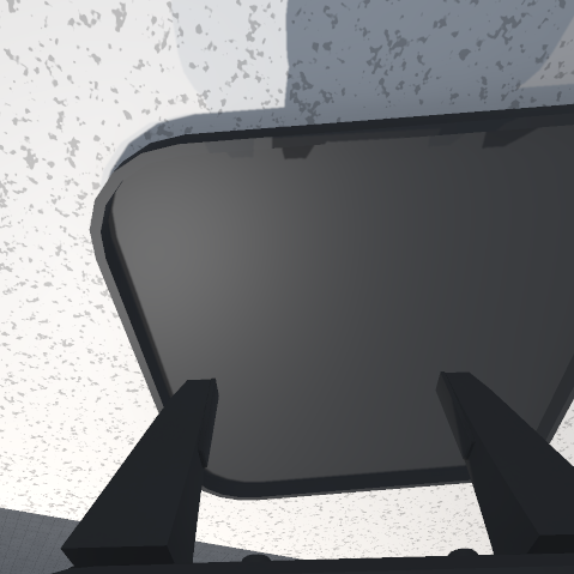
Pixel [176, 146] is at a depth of 143 mm.
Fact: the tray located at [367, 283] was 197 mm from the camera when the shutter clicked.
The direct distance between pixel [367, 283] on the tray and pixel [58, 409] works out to 205 mm.
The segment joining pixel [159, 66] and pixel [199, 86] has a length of 15 mm.
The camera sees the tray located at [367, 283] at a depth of 197 mm.
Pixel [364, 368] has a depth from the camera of 235 mm.
